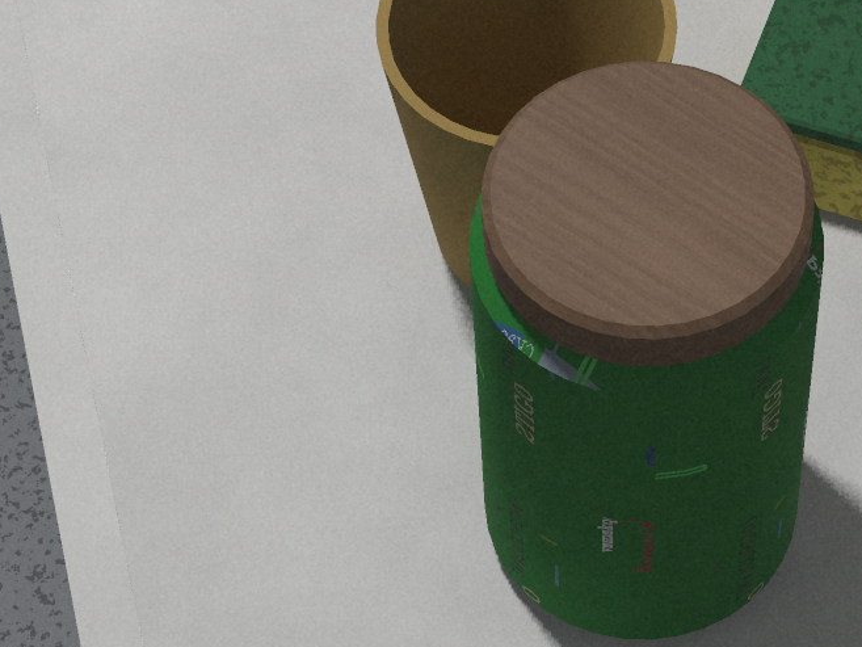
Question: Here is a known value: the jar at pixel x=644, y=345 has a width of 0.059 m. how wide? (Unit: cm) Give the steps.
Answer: Physical span = 5.9 cm, as given
No estimate is needed, so the answer is 5.9 cm.
